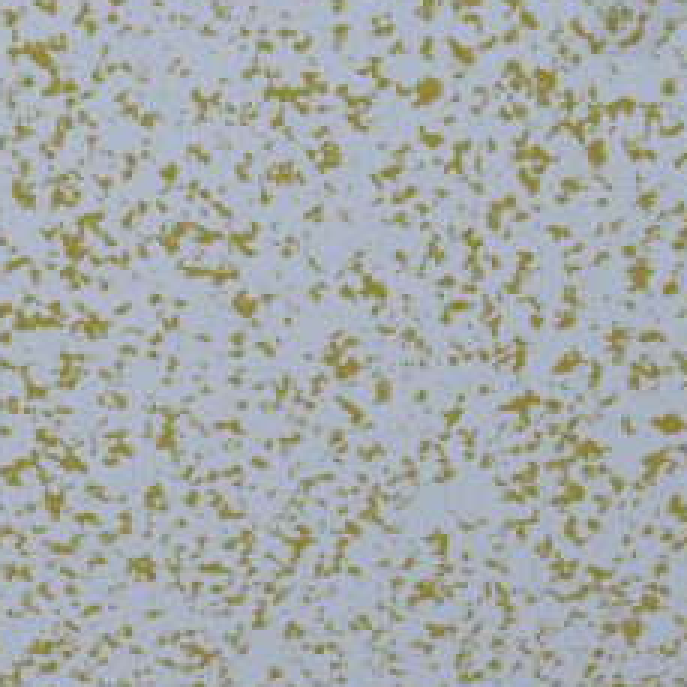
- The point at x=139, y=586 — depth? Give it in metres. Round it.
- 0.15 m
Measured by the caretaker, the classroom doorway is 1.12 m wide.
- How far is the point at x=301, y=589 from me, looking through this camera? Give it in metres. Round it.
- 0.16 m
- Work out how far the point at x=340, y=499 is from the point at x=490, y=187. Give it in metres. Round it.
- 0.04 m
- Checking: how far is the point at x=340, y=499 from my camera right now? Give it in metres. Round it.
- 0.15 m
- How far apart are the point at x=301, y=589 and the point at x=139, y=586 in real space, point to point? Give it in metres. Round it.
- 0.02 m
